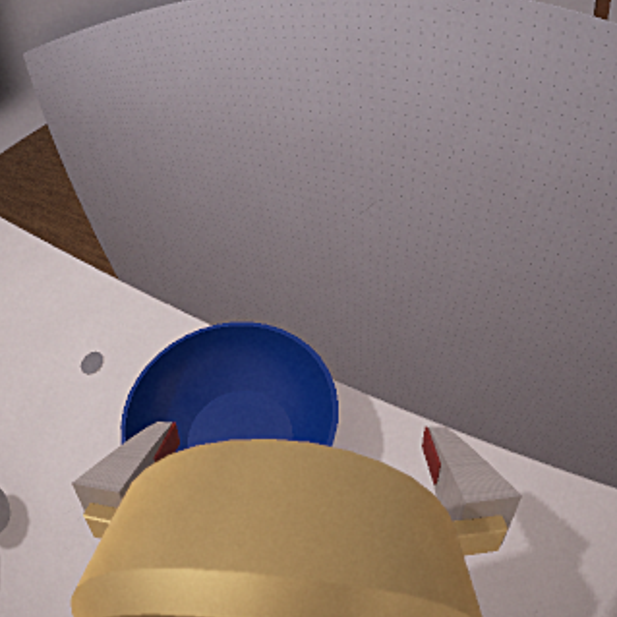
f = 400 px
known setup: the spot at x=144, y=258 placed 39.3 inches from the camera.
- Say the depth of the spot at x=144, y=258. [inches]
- The spot at x=144, y=258 is at a depth of 39.3 inches.
